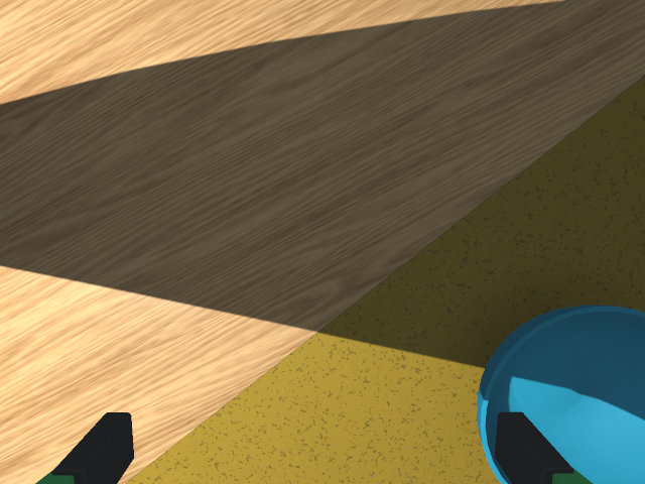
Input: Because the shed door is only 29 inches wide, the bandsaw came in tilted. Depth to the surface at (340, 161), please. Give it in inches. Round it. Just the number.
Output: 10
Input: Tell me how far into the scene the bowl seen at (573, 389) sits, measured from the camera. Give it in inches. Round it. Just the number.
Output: 11
